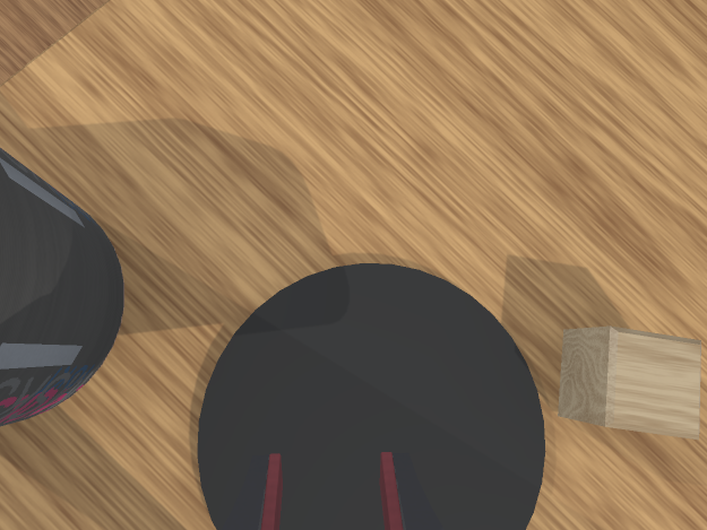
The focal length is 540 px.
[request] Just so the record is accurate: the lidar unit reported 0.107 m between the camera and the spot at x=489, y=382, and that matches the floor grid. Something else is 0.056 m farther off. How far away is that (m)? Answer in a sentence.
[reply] That would be 0.163 m.
